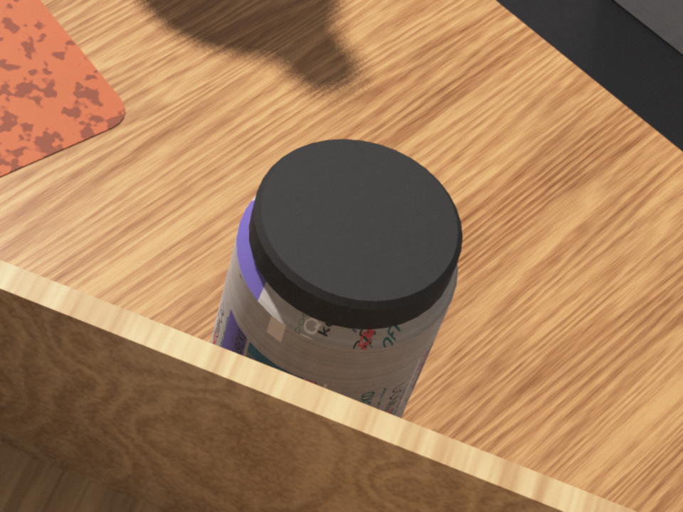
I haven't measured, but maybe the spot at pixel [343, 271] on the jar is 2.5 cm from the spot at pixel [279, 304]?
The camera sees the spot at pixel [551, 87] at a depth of 81.9 cm.
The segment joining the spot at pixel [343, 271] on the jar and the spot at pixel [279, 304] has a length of 2.4 cm.
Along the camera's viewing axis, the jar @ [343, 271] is 55.5 cm out.
